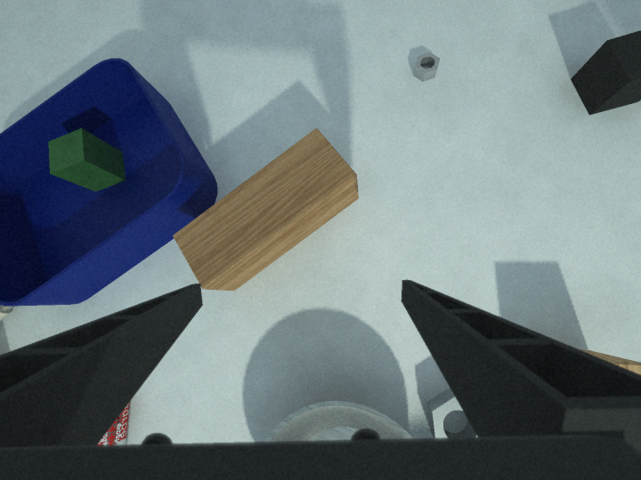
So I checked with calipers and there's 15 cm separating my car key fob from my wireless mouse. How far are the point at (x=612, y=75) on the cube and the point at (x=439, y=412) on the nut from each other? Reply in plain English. Measured point to point, the point at (x=612, y=75) on the cube and the point at (x=439, y=412) on the nut are 26.7 cm apart.
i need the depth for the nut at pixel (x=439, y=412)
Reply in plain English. The range from the camera to the nut at pixel (x=439, y=412) is 18 cm.
